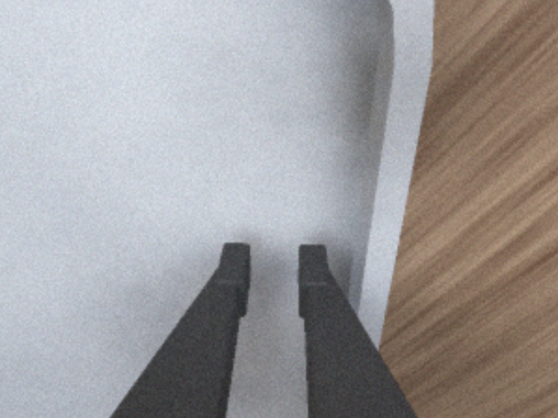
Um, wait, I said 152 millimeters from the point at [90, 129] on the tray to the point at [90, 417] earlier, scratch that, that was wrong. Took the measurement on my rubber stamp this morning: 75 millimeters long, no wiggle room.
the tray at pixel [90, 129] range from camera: 98 millimeters
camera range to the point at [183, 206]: 110 millimeters
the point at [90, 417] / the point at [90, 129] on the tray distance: 129 millimeters
